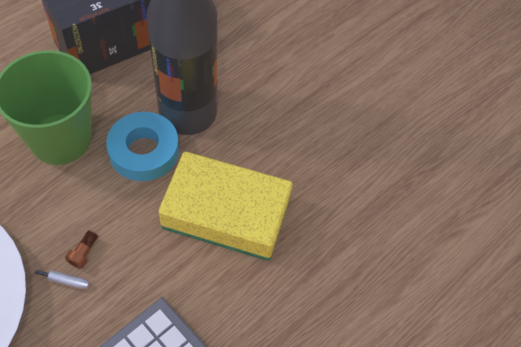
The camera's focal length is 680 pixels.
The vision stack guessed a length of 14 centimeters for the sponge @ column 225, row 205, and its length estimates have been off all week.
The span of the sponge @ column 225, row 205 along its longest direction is 10.6 centimeters.
